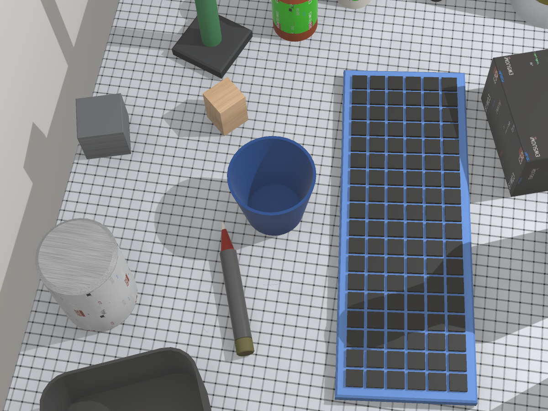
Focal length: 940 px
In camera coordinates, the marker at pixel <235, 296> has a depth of 90.8 cm.
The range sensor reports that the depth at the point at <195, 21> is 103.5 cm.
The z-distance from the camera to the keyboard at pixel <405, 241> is 91.4 cm.
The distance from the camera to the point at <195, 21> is 103.5 cm.
